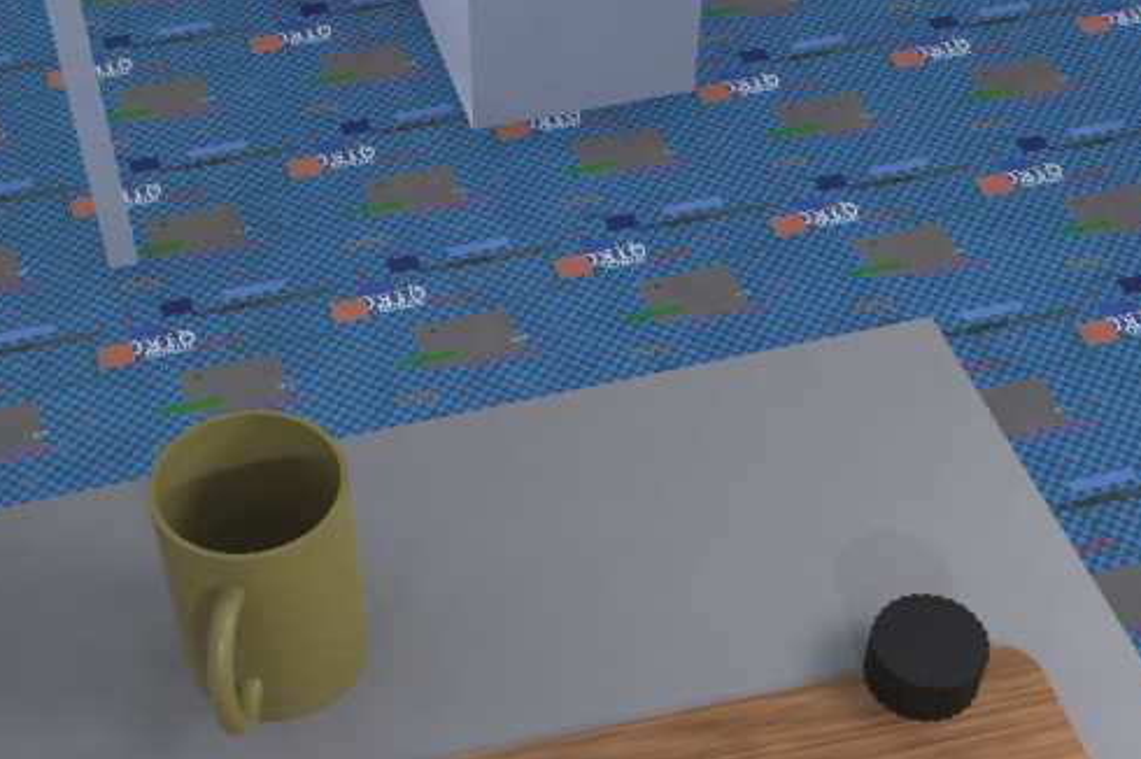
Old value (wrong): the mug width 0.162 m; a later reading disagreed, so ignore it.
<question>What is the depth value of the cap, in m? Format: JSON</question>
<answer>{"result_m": 0.751}</answer>
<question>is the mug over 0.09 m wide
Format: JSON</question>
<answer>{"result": false}</answer>
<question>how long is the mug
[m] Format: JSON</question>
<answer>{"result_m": 0.132}</answer>
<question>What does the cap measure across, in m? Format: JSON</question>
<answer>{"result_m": 0.048}</answer>
